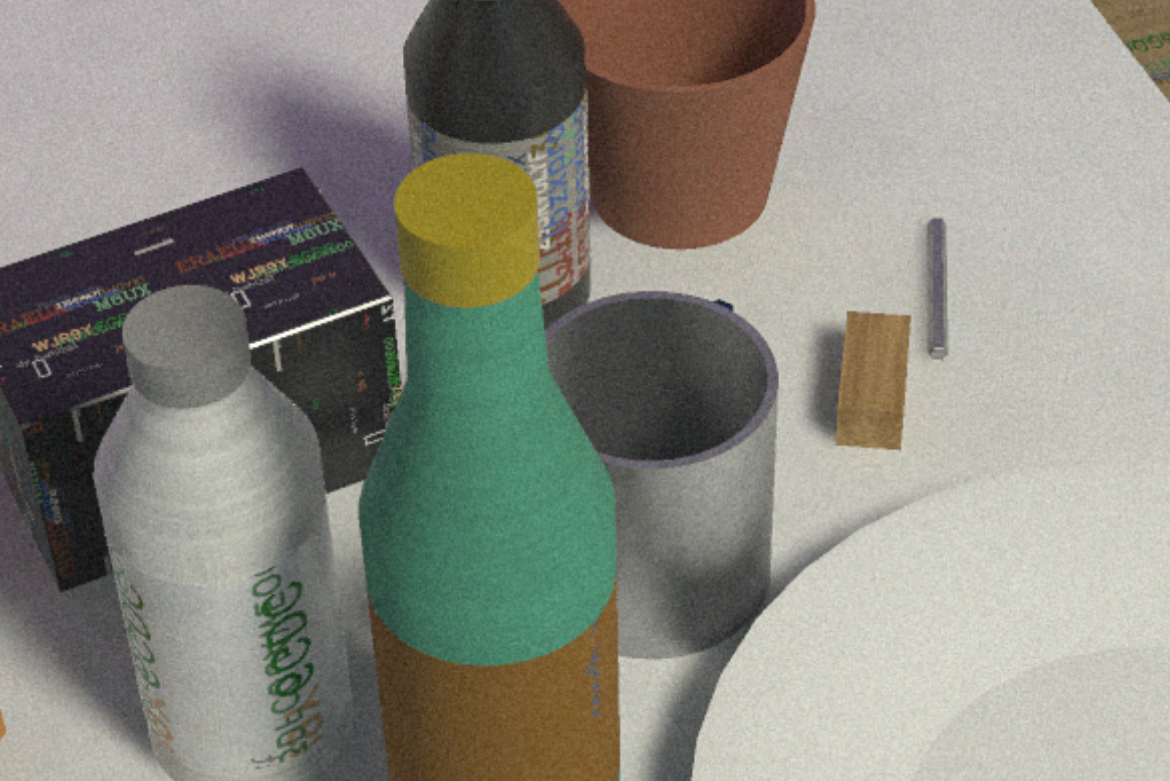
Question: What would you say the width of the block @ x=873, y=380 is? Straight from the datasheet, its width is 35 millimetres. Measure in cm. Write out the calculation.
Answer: Actual size = 3.5 cm (given)
Answer: 3.5 cm
